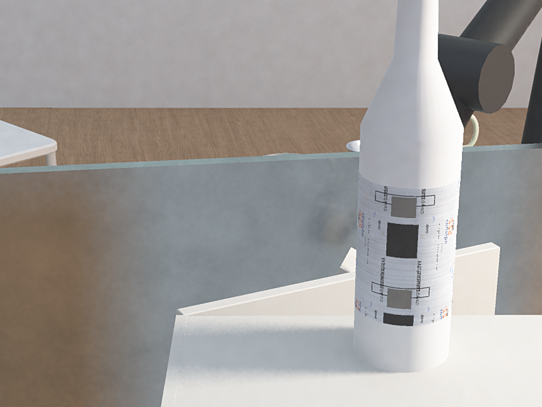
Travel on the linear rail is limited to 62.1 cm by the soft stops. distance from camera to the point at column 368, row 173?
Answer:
around 78.8 cm
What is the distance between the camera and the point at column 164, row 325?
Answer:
around 131.2 cm
